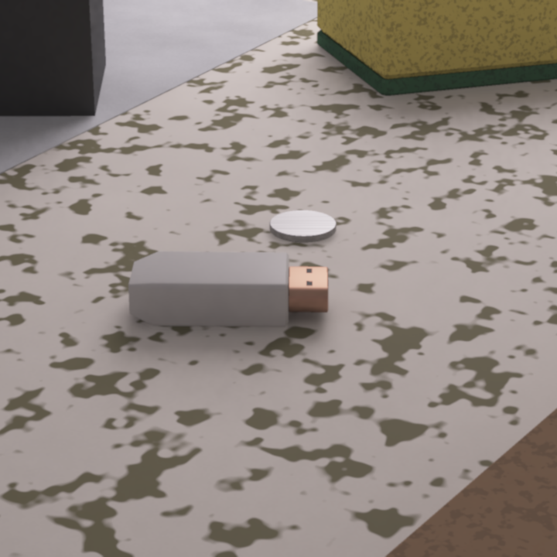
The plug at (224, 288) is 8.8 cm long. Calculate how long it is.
8.8 cm
